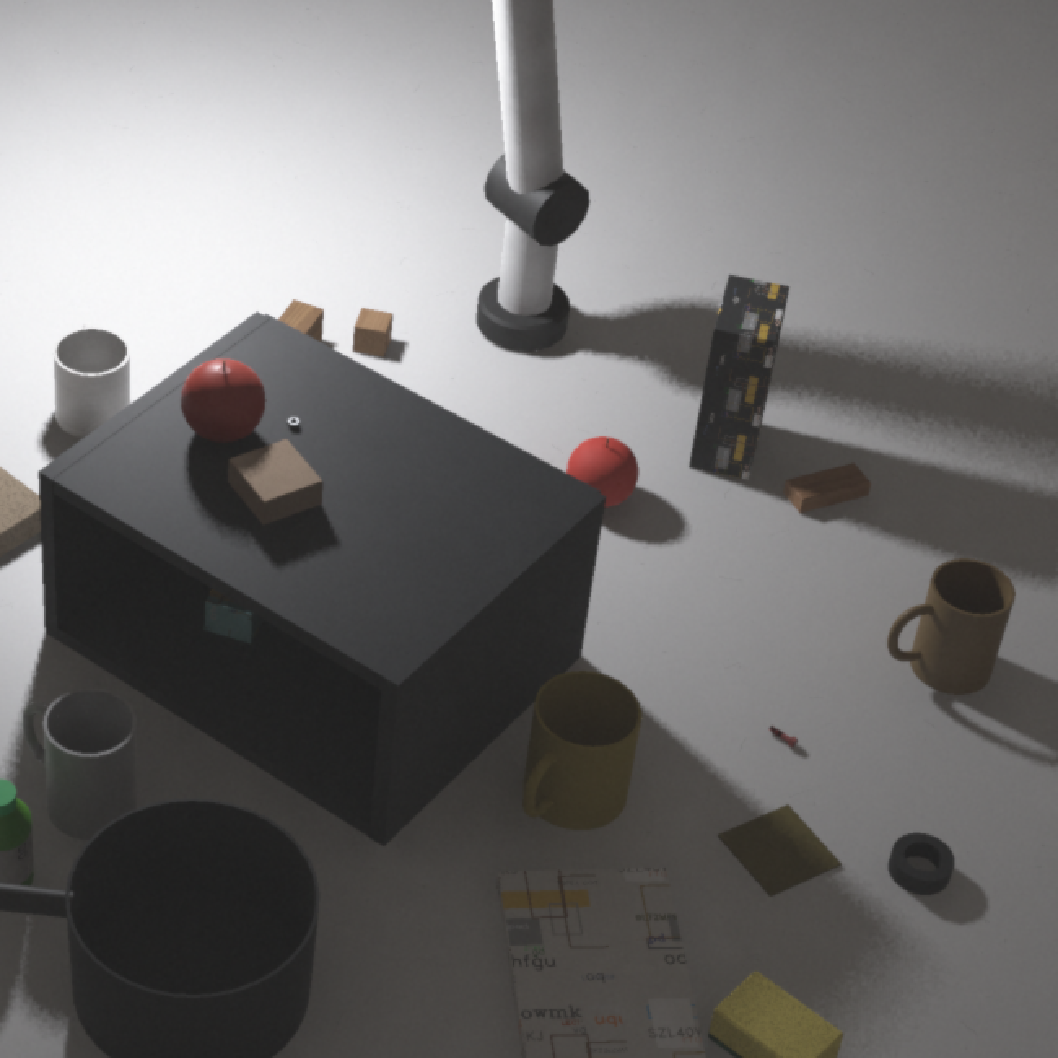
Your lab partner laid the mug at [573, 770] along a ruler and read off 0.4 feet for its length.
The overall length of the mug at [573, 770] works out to 0.4 feet.
